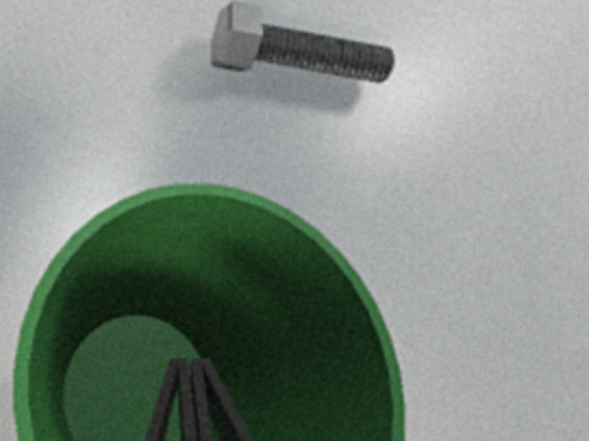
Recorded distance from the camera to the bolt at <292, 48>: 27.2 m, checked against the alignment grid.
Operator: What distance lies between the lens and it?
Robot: 27.2 m can't be right. It looks like about 27.2 centimetres.
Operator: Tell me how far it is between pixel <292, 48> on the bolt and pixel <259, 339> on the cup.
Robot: Roughly 15.1 centimetres.
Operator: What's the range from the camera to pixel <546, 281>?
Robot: I'd estimate 31.4 centimetres.
